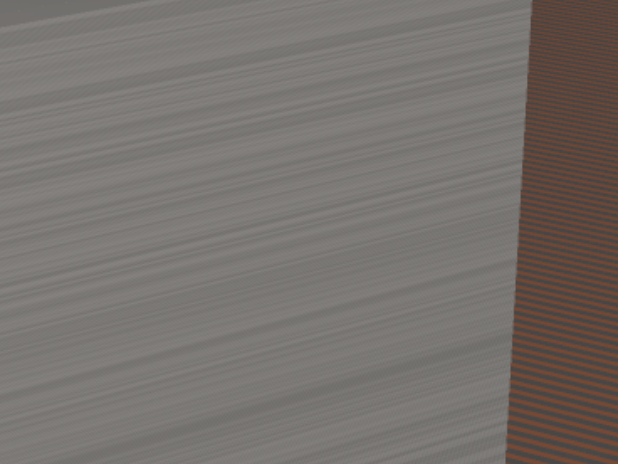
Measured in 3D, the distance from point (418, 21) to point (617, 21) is 140.8in.
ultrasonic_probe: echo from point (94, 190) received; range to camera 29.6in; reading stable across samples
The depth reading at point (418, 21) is 31.2in.
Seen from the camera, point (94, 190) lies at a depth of 29.6in.
